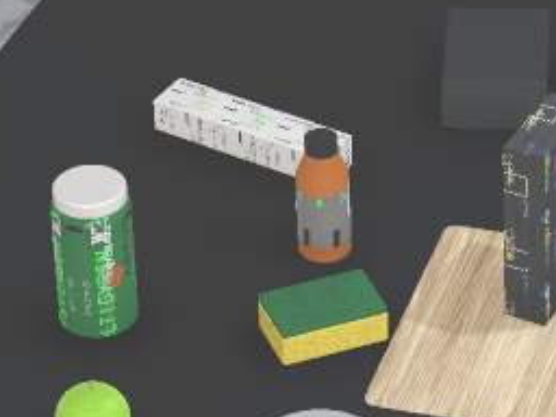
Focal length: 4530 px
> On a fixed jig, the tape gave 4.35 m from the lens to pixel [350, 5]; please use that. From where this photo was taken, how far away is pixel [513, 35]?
4.2 m.
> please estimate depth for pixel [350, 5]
4.35 m.
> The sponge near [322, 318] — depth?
3.89 m.
